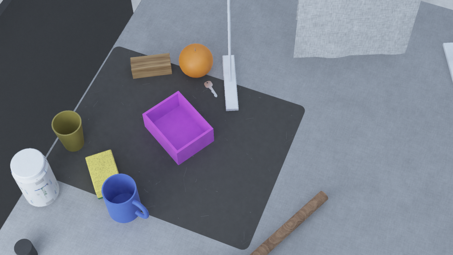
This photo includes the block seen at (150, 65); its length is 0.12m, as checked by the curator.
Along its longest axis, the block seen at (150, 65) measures 0.12m.
